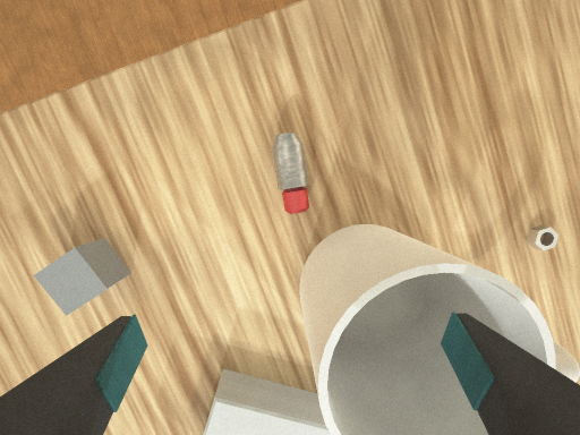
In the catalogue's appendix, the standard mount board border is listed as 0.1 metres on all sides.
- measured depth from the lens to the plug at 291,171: 0.16 metres
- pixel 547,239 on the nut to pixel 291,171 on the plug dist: 0.16 metres
